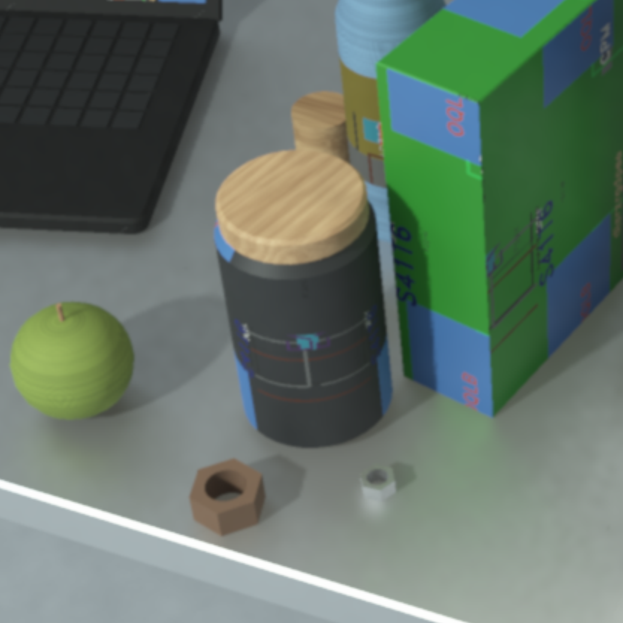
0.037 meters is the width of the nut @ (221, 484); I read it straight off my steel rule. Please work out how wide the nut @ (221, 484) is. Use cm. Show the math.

Real span = 3.7 cm (from the question)
So the width is 3.7 cm.
